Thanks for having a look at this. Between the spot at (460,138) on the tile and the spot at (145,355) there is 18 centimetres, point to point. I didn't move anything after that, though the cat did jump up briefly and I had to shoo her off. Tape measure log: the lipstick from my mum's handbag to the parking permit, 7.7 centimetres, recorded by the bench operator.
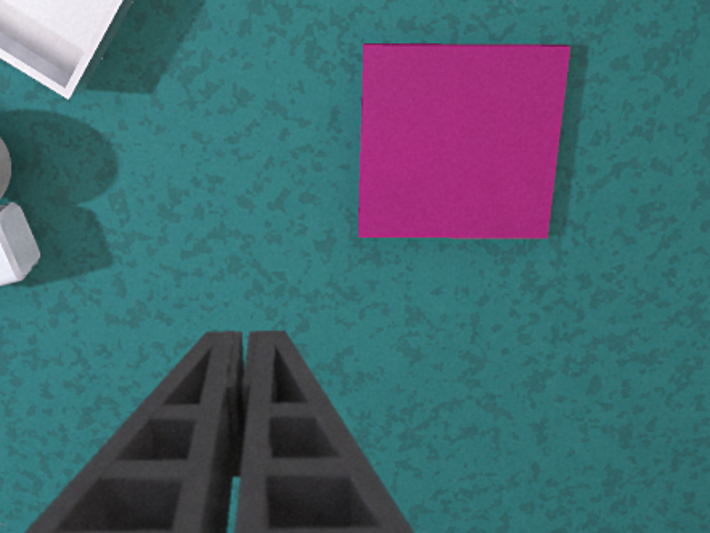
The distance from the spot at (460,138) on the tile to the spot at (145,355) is 18 centimetres.
